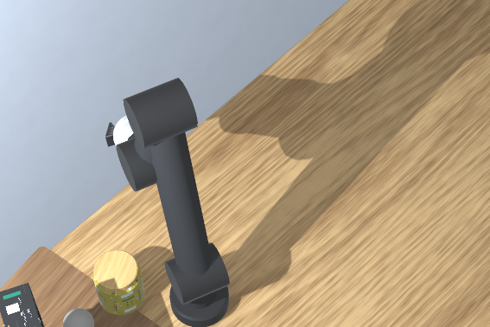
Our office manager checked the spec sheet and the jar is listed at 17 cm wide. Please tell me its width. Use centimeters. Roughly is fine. 17 cm
